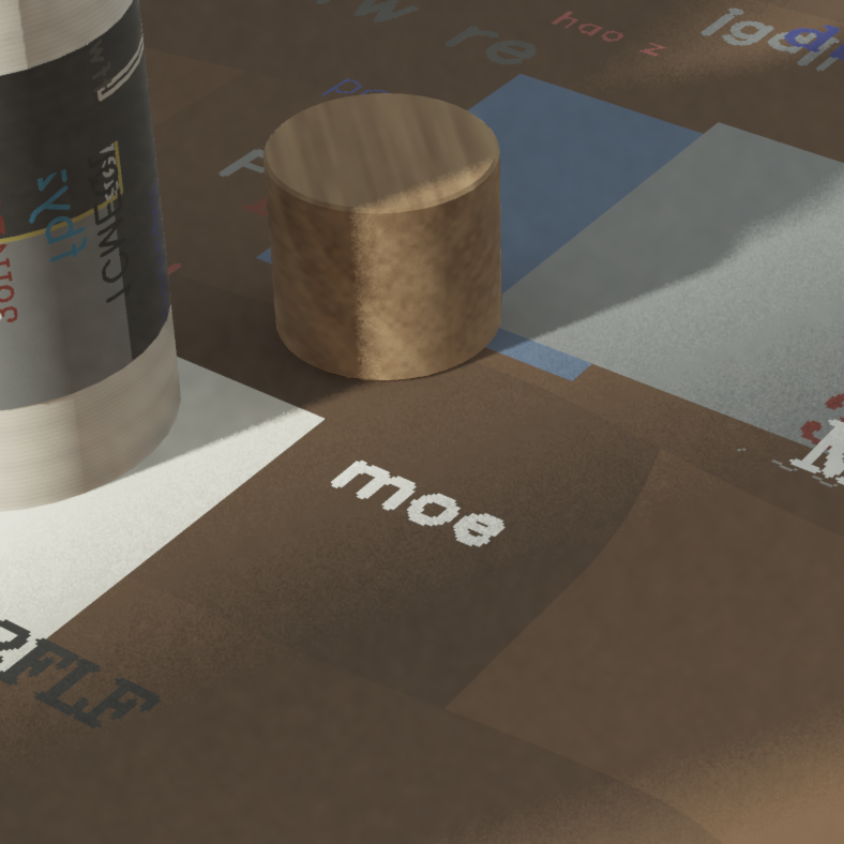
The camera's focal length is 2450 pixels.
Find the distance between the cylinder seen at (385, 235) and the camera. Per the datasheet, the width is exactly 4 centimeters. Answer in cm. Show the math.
Physical size = 4.0 cm, as given
Endpoints: (270, 238), (500, 235)
Size in the image = sqrt((500 - 270)**2 + (238 - 235)**2) = 230 px
Depth = focal length * physical size / size in the image = 2450 * 4.0 / 230 = 42.6 cm
